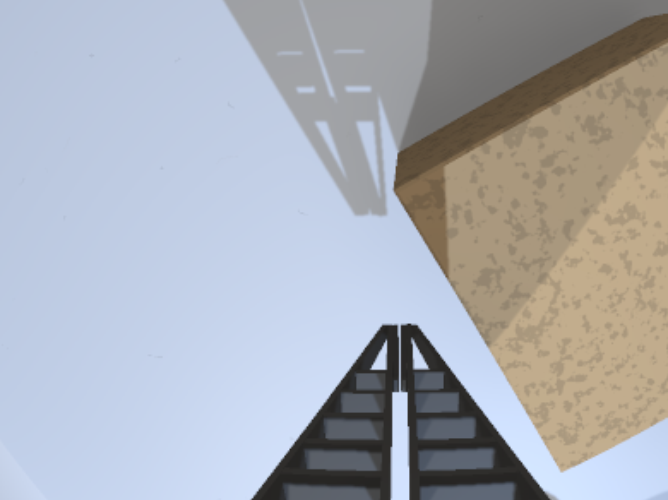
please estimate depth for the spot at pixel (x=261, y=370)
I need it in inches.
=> around 7.9 inches
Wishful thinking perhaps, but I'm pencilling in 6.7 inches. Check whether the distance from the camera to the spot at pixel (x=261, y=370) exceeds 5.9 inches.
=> yes
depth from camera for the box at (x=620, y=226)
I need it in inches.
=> around 4.2 inches
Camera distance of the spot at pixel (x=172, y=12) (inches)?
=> around 6.2 inches
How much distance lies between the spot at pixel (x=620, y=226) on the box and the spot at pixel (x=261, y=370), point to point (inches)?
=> around 5.7 inches
